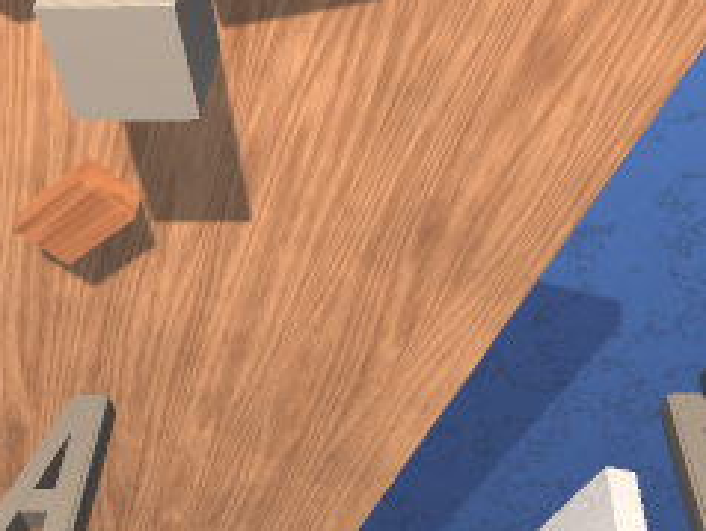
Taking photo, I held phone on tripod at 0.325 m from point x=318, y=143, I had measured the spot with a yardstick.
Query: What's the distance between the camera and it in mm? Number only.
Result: 325
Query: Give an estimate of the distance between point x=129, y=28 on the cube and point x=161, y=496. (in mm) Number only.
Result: 381
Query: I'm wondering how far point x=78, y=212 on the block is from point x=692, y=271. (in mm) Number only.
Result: 1272
